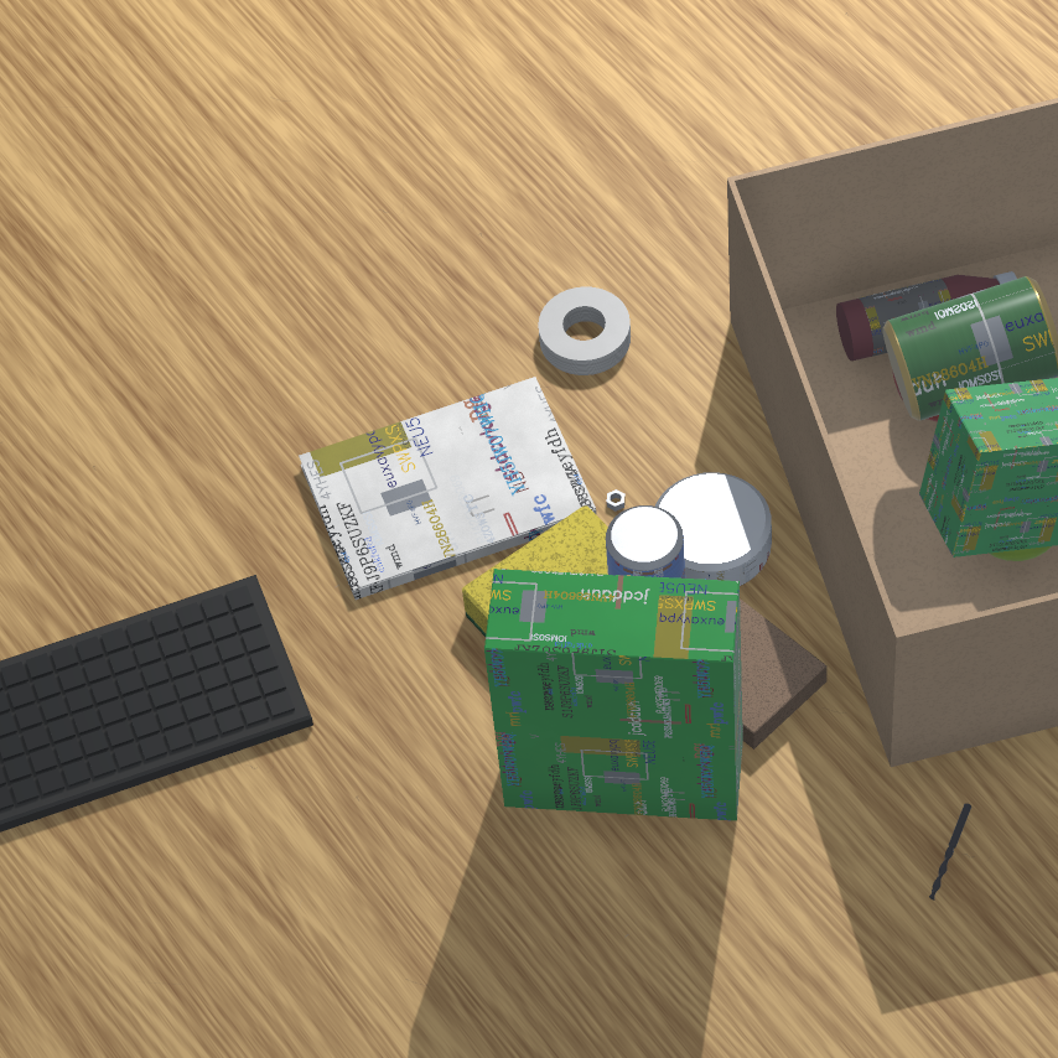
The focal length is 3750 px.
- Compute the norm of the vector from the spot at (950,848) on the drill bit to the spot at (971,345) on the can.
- Roughly 0.35 m
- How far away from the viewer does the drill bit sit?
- Roughly 2.54 m
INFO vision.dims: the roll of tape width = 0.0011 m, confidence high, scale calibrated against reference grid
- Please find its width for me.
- Roughly 0.07 m. The 0.0011 m figure must have the wrong number or unit.
